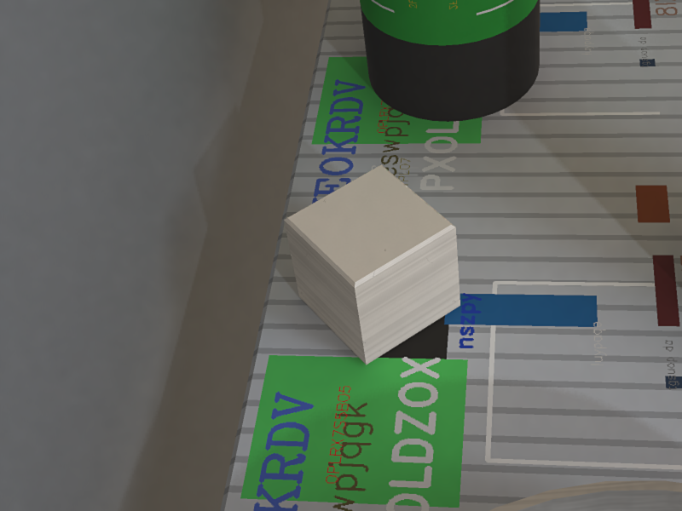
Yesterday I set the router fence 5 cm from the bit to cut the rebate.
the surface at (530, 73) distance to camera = 52.2 cm
